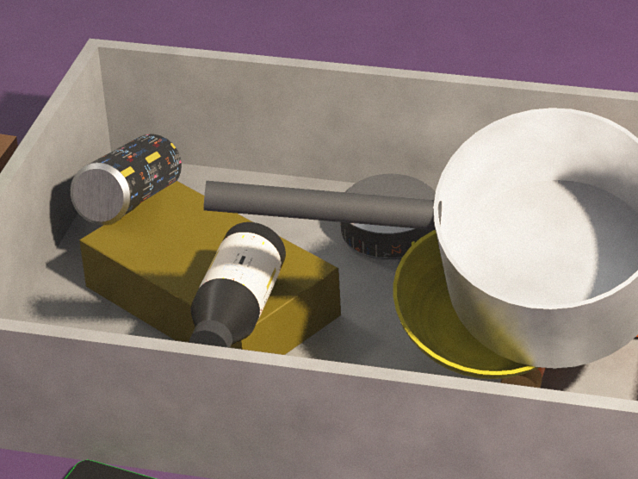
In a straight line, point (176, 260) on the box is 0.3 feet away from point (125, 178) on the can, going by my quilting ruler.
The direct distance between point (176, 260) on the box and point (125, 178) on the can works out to 0.3 feet.
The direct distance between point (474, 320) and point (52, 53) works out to 2.4 feet.
